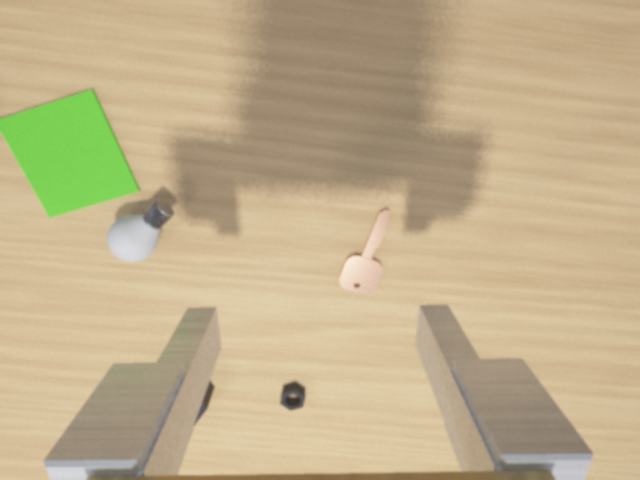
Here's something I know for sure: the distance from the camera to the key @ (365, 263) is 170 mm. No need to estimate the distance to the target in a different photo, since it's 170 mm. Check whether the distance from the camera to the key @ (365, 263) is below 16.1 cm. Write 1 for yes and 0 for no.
0
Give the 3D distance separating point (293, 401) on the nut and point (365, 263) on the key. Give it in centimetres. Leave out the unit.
8.3
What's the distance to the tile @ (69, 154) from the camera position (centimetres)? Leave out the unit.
15.2
